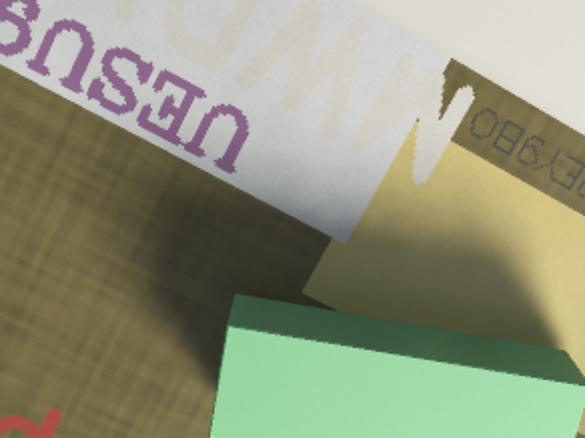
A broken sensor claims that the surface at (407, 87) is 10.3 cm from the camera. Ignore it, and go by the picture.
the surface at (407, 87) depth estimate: 22.3 cm
